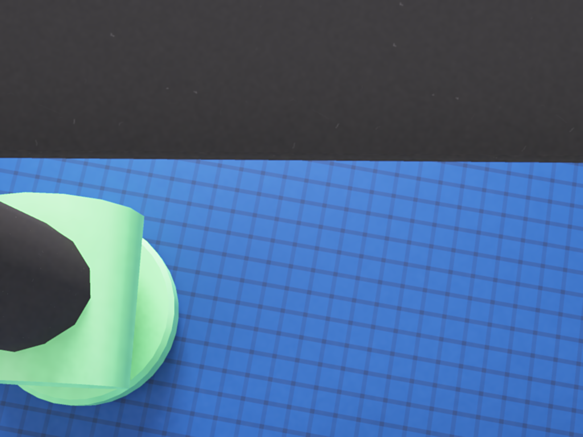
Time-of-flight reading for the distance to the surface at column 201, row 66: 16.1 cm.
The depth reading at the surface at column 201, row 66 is 16.1 cm.
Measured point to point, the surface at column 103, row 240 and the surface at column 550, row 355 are 36.7 cm apart.
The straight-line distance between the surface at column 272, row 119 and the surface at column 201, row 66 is 2 cm.
